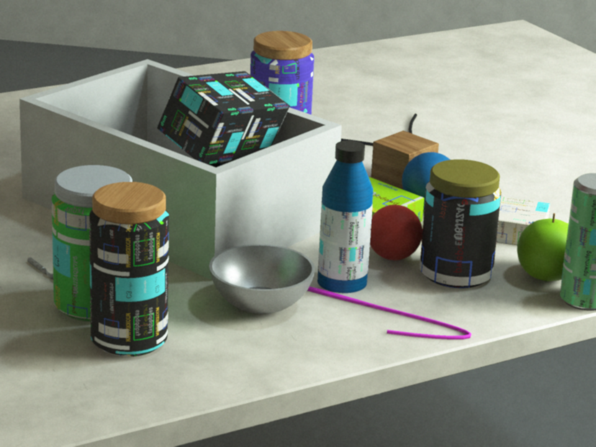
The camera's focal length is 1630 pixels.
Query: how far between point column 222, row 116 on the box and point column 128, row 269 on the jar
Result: about 0.27 m
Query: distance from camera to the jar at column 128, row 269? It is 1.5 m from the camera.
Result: 1.5 m
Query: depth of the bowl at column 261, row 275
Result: about 1.69 m
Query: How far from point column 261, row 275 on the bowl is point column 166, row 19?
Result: about 2.87 m
